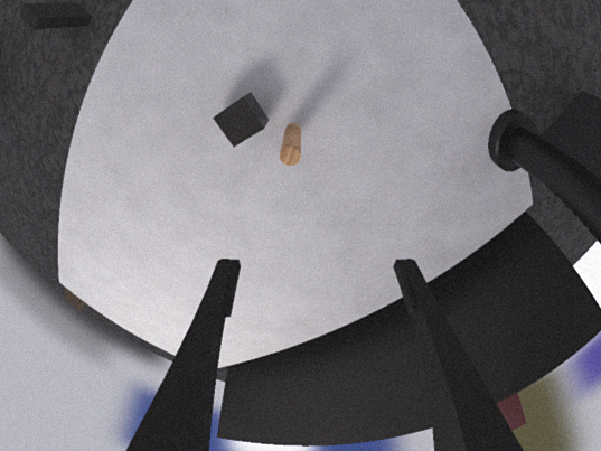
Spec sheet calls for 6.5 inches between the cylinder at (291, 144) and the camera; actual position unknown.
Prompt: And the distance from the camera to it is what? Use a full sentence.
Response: The cylinder at (291, 144) has a depth from the camera of 7.5 inches.

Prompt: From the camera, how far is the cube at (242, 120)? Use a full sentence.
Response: The depth of the cube at (242, 120) is 8.3 inches.

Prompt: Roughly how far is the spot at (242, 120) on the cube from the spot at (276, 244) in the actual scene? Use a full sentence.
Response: The Euclidean distance from the spot at (242, 120) on the cube to the spot at (276, 244) measures 7.7 inches.

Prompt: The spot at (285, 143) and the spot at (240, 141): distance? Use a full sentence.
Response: The distance from the spot at (285, 143) to the spot at (240, 141) is 2.3 inches.

